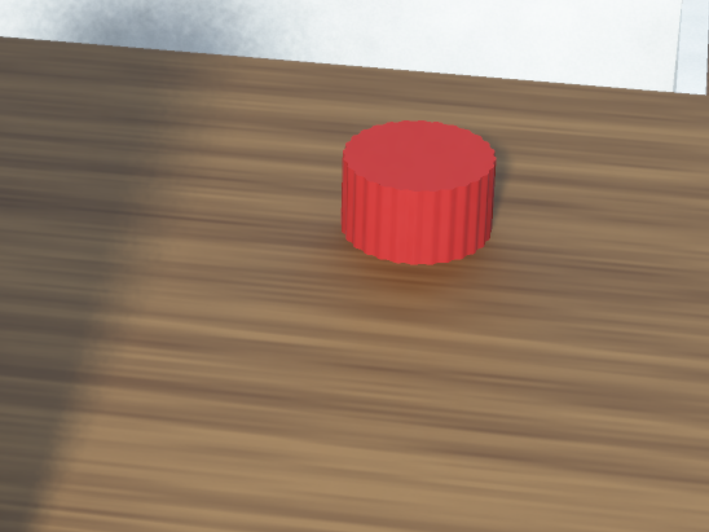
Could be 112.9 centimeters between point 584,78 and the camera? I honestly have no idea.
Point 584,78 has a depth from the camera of 75.9 centimeters.
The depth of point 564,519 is 45.2 centimeters.
